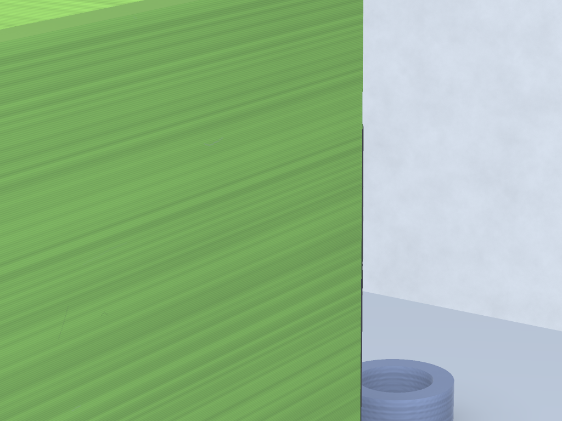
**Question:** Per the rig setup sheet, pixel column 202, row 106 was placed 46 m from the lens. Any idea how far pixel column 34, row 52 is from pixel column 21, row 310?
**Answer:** Roughly 5.8 cm.

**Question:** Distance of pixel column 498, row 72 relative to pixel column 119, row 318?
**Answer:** The distance is about 274 cm.

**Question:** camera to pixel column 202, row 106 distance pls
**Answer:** About 45.7 cm, going by the photo. Is 46 m a typo?

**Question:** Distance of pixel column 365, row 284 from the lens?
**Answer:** Looks like 334 cm.

